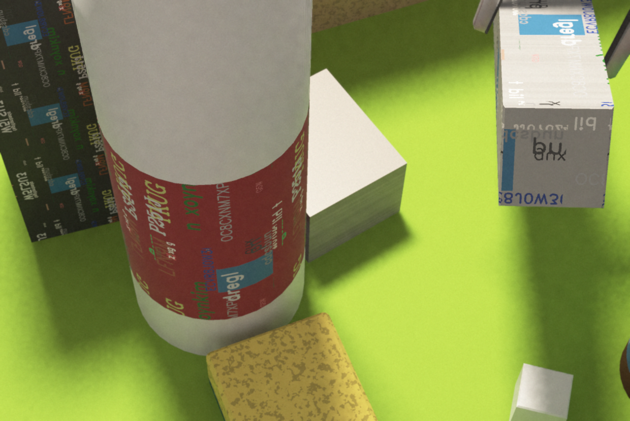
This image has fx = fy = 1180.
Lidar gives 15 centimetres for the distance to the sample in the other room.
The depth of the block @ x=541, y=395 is 55.9 centimetres.
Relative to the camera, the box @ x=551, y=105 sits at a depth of 45.3 centimetres.
